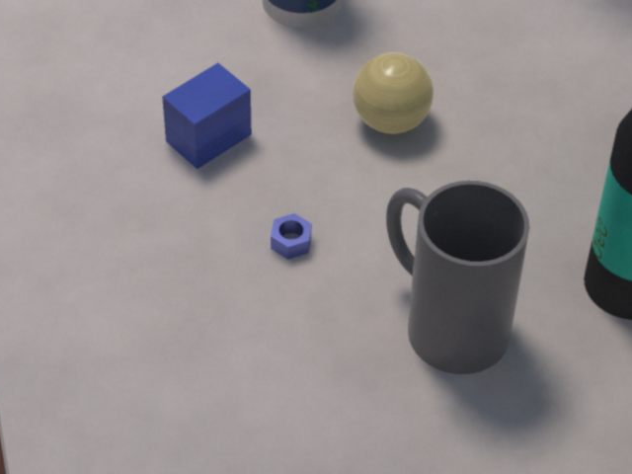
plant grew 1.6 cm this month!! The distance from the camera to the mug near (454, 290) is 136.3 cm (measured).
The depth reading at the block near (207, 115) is 155.7 cm.
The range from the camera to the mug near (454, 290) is 136.3 cm.
